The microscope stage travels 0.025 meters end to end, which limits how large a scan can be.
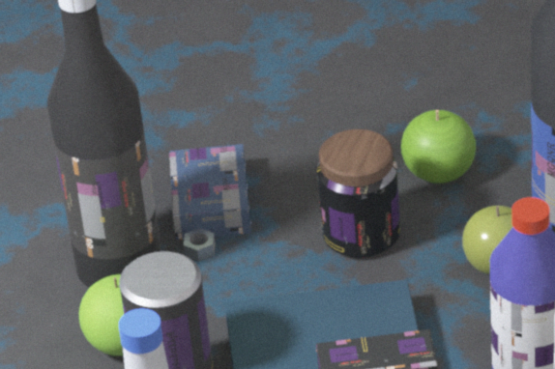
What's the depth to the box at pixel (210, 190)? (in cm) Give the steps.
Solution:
Actual size ≈ 6.7 cm
Edges: (172, 195), (247, 188)
Apparent size = √((247 - 172)² + (195 - 188)²) = 75 px
Focal length ≈ 2500 px
Depth = focal length × actual size / apparent size = 2500 × 6.7 / 75 = 223.3 cm
